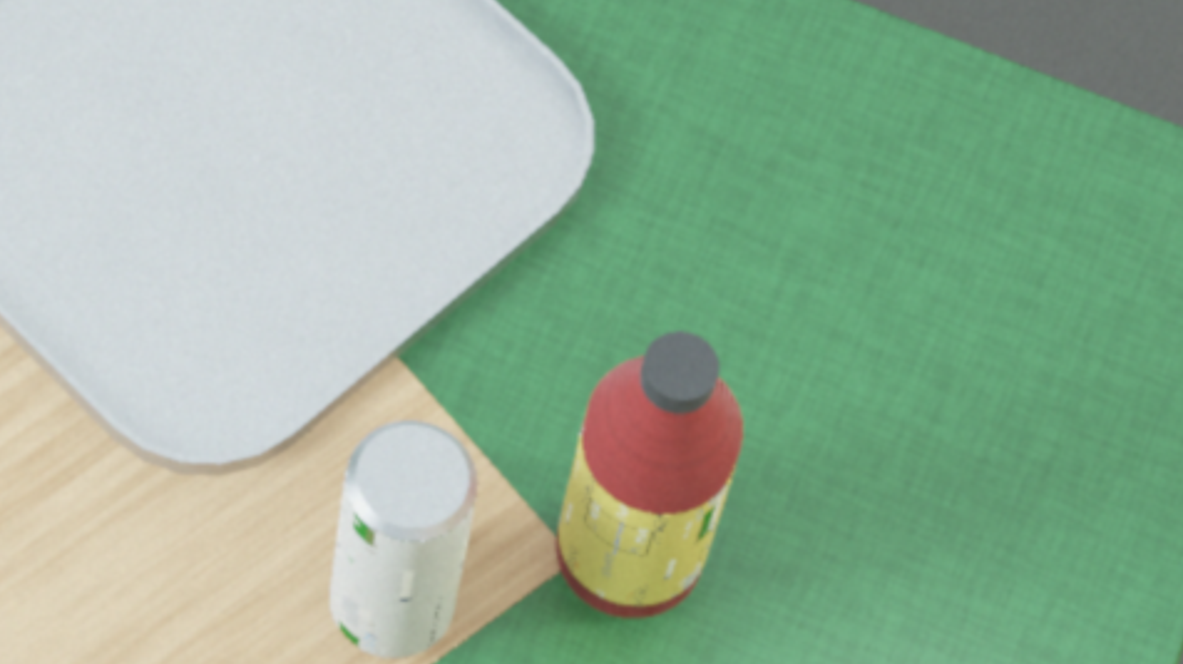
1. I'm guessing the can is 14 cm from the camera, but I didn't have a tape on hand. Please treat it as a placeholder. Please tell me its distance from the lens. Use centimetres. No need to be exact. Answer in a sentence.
The camera is separated from the can by 175 cm.
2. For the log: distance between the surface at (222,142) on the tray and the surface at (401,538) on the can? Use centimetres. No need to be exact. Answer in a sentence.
The surface at (222,142) on the tray and the surface at (401,538) on the can are 29 cm apart.
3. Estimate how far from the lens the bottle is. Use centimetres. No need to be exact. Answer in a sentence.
Measured from the camera, the bottle is 175 cm away.
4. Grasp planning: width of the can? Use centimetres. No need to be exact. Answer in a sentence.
The width of the can is 5 cm.
